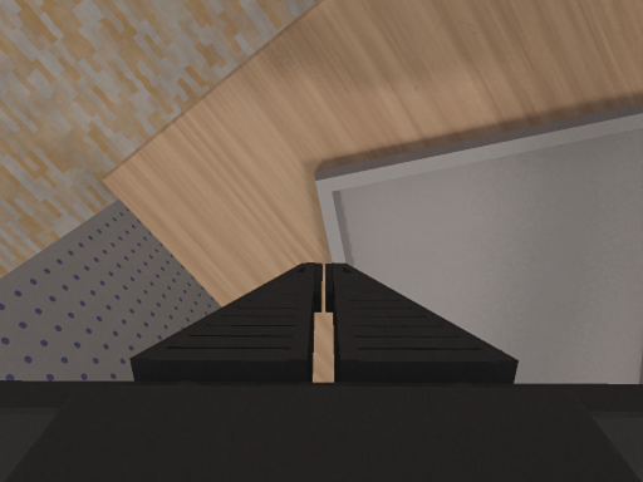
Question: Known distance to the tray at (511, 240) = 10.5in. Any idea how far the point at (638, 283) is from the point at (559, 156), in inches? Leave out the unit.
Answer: 4.4

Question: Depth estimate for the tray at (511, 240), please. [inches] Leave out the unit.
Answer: 10.5

